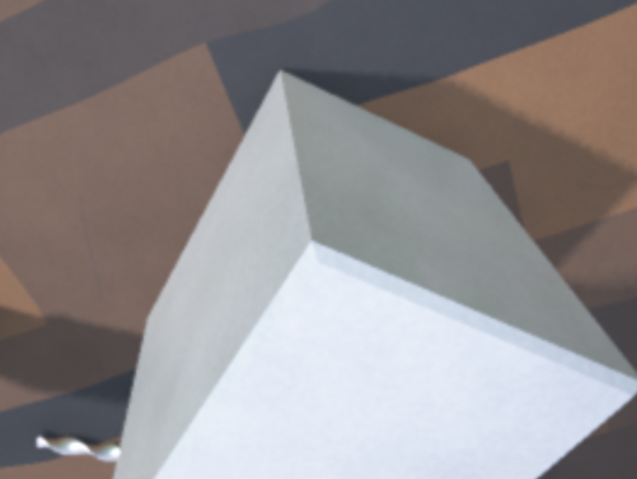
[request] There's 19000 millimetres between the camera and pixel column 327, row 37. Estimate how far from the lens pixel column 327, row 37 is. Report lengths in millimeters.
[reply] Roughly 95 millimetres. The 19000 millimetres figure must have the wrong number or unit.
